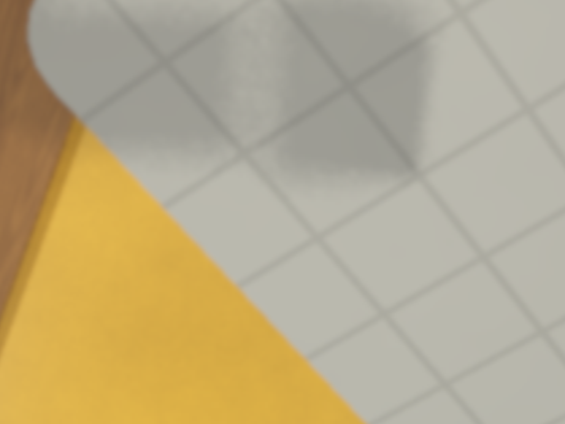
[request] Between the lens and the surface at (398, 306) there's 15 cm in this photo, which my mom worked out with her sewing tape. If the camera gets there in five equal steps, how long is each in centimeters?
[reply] 3 cm.
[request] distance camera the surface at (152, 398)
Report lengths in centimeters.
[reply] 16 cm.
